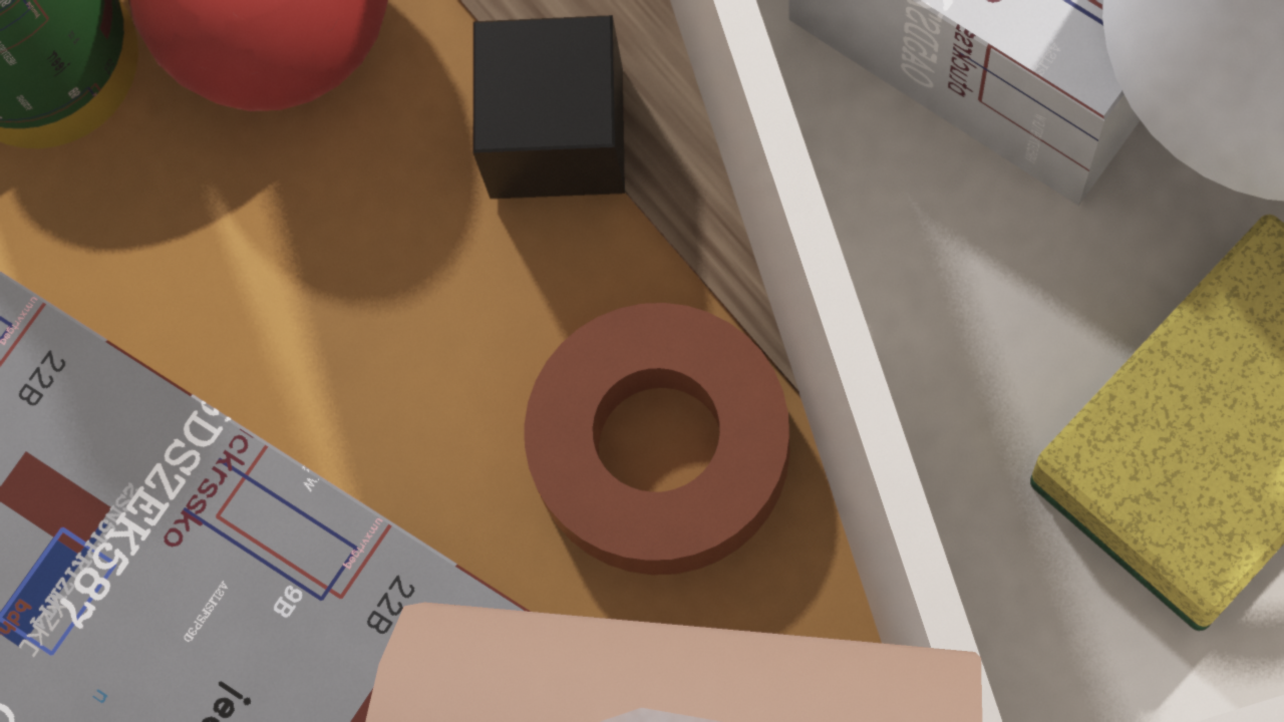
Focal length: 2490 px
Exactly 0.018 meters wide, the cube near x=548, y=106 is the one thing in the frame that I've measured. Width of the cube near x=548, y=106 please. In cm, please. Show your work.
Physical size ≈ 1.8 cm (from the question)
No estimate is needed, so the answer is 1.8 cm.
